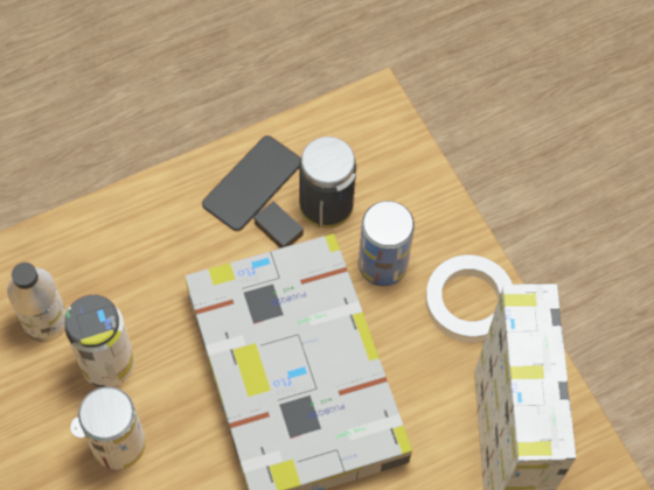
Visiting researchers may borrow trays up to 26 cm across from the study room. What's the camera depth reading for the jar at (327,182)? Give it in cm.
165
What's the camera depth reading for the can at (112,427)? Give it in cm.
151
